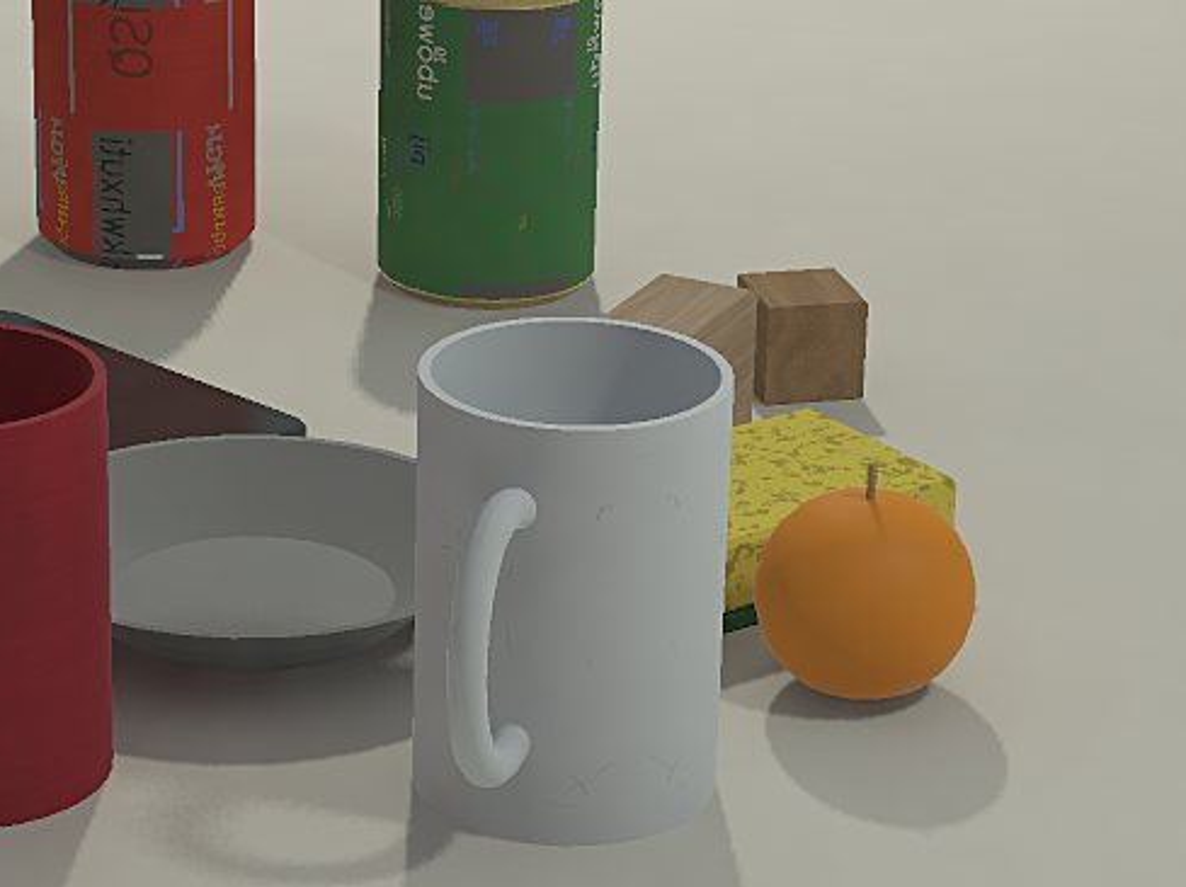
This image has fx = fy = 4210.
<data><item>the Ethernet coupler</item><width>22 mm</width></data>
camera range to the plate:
1212 mm.
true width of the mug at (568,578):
77 mm.
